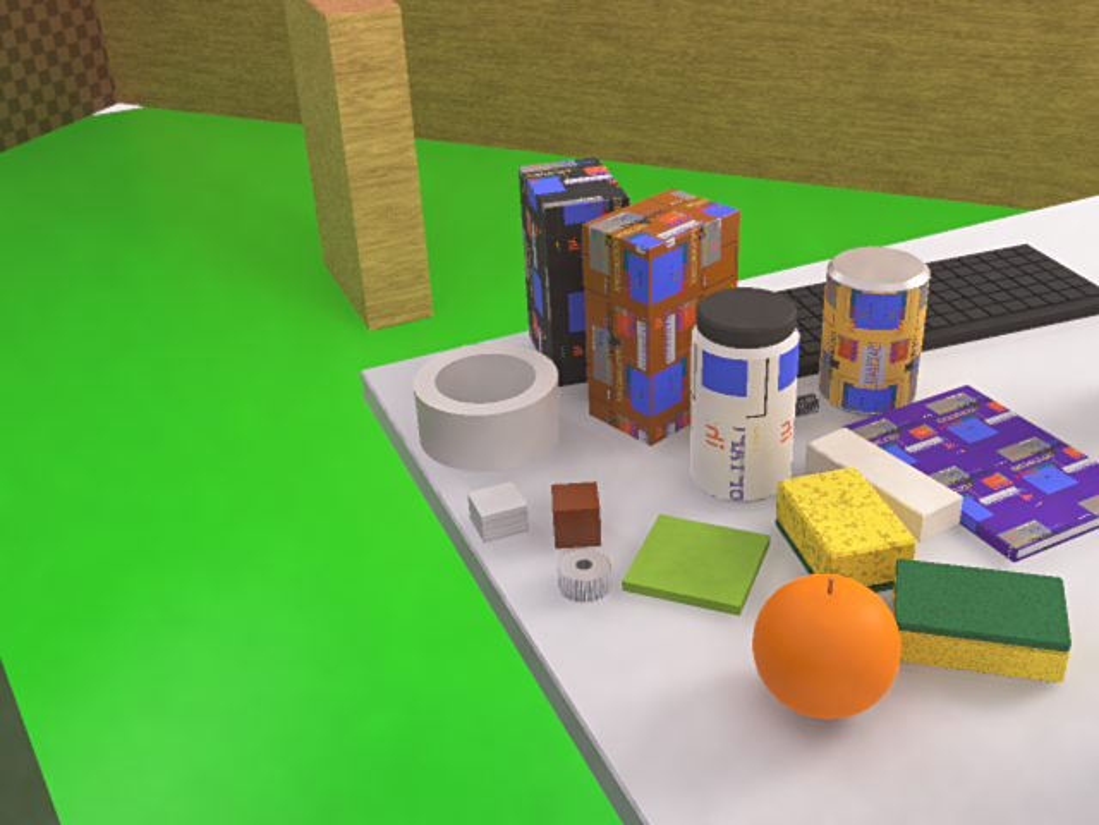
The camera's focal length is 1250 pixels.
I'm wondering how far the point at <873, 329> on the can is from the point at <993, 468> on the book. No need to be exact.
Approximately 5 inches
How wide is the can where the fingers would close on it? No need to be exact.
Approximately 3 inches
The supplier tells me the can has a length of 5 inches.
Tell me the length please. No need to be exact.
5 inches
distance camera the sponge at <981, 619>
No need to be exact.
Approximately 28 inches
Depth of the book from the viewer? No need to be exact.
Approximately 35 inches
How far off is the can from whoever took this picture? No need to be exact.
Approximately 36 inches
